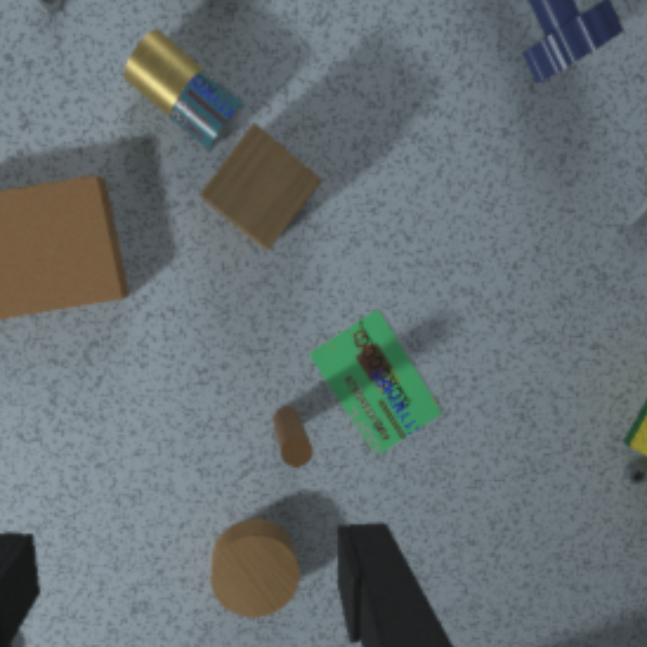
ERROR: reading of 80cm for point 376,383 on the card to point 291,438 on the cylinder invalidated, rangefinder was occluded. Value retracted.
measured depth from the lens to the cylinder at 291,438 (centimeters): 31
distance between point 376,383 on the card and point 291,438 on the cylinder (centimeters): 9
